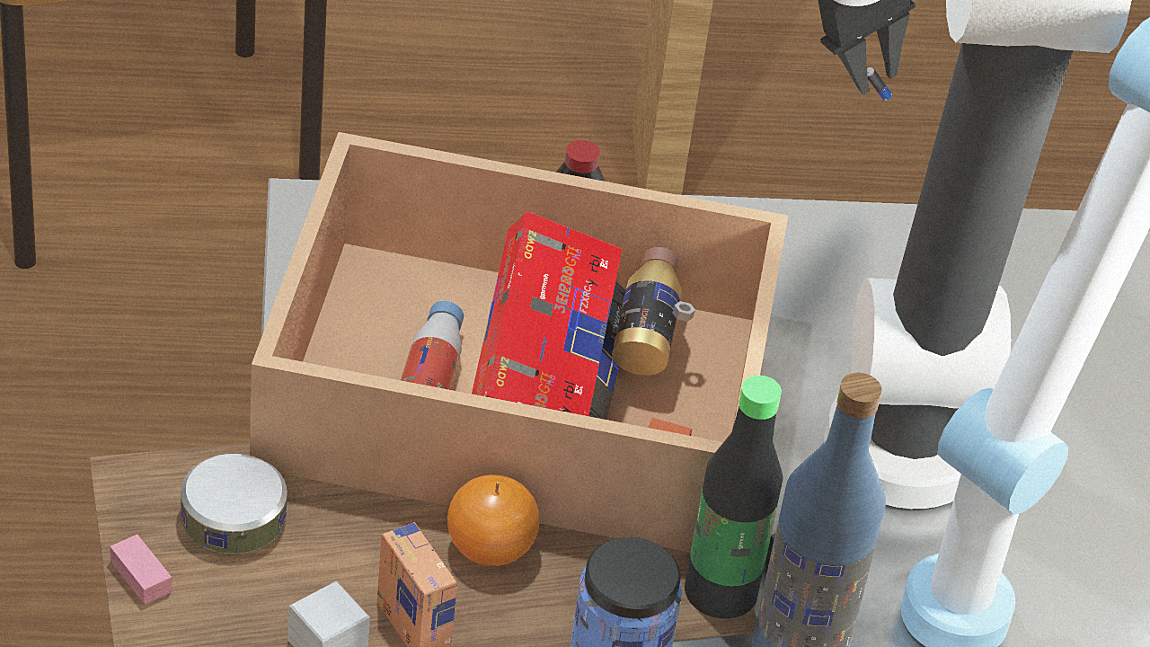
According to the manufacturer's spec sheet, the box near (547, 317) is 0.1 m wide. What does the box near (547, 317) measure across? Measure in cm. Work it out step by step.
True size = 10.0 cm (your figure)
No estimate is needed, so the answer is 10.0 cm.
